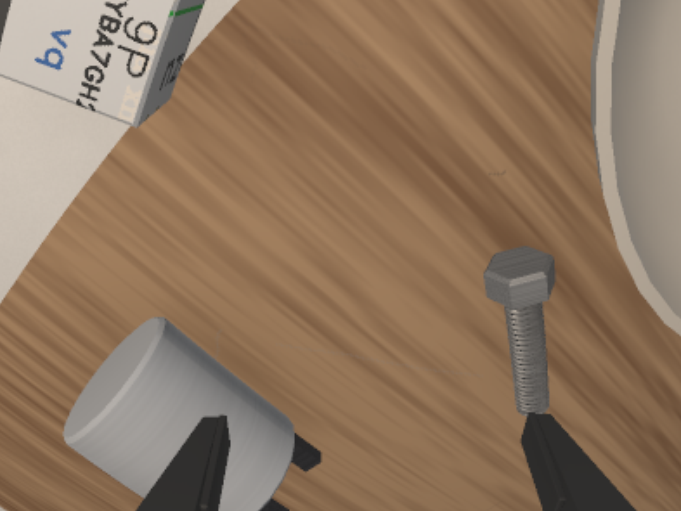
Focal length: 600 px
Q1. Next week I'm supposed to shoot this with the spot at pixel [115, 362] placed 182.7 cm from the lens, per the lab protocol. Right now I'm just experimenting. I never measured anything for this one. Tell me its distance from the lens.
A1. About 14.3 cm.

